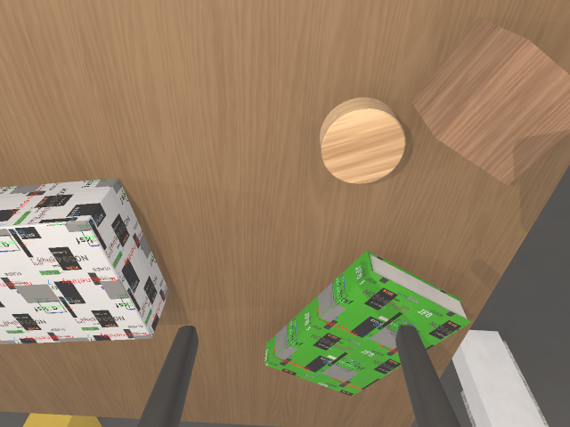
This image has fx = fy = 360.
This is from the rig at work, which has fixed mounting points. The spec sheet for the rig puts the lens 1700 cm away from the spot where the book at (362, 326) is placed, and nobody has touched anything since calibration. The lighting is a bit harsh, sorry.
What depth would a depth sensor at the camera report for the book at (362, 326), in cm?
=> Roughly 33.8 cm. The 1700 cm figure must have the wrong number or unit.
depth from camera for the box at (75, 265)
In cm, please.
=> About 25.8 cm.
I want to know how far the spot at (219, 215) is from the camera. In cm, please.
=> About 29.6 cm.
